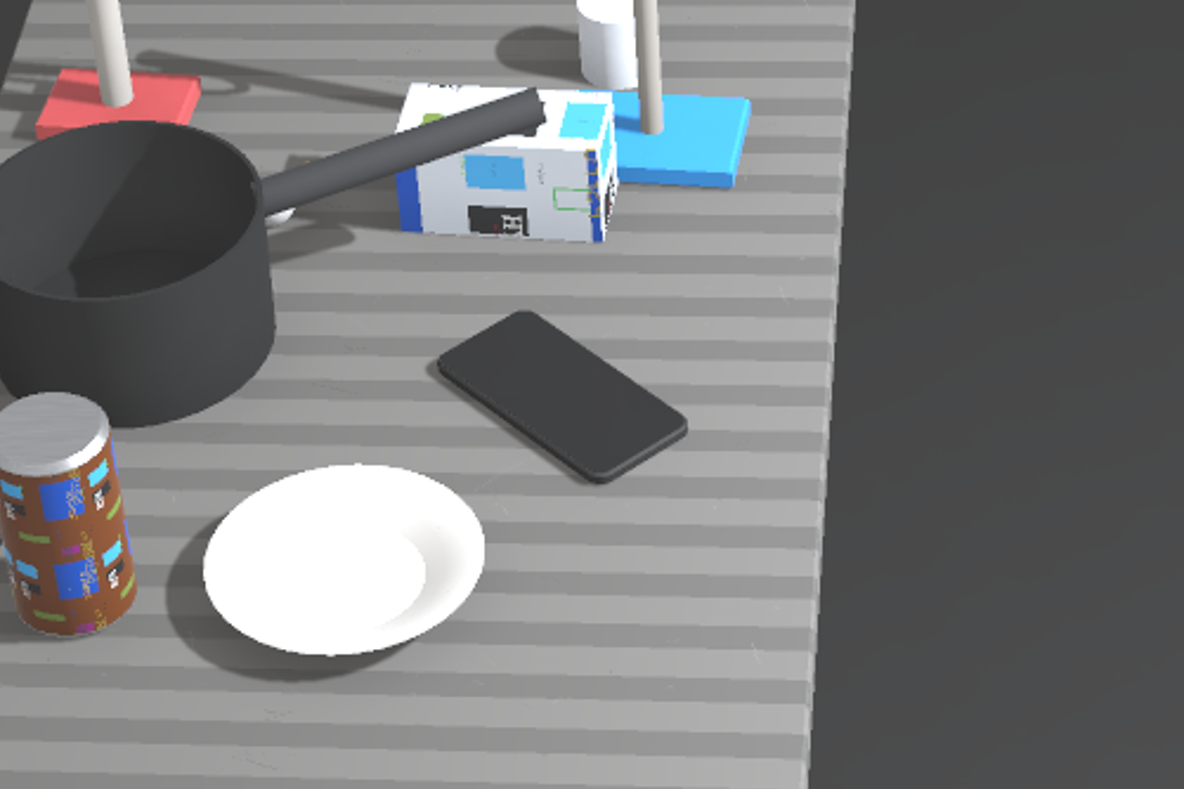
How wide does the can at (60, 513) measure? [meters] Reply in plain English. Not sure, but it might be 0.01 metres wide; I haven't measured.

The can at (60, 513) measures 0.06 metres across.

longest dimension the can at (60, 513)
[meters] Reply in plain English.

The overall length of the can at (60, 513) works out to 0.13 metres.

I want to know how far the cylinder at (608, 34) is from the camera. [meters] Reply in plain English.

The camera depth at the cylinder at (608, 34) is 2.46 metres.

